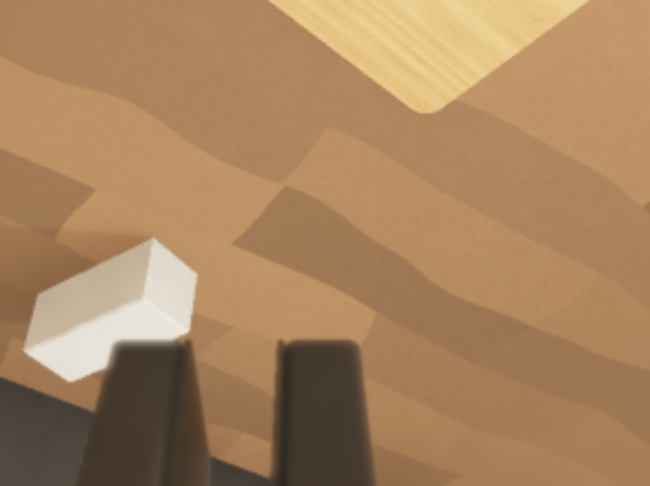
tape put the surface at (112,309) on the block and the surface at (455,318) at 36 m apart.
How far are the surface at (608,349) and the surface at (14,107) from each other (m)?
0.353 m.
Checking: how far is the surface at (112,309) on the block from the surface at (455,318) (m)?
About 0.192 m, going by the photo. Is 36 m a typo?
